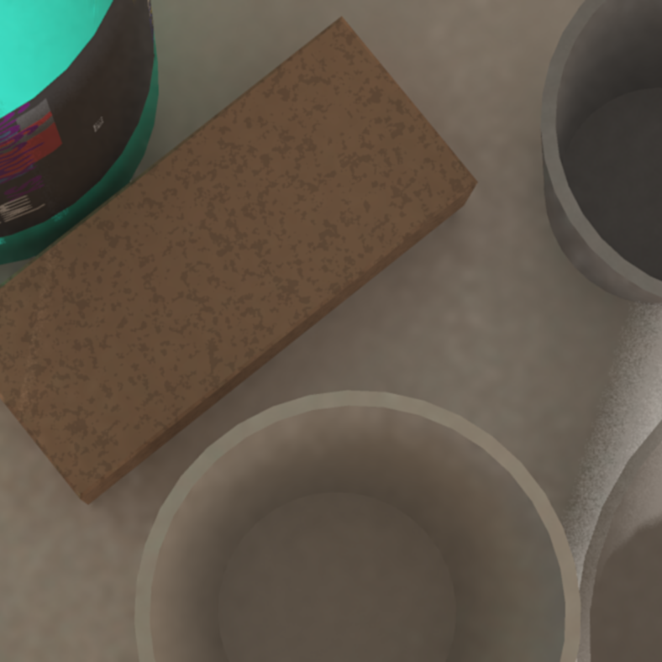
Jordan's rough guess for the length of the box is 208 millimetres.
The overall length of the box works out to 112 millimetres.
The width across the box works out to 50 millimetres.
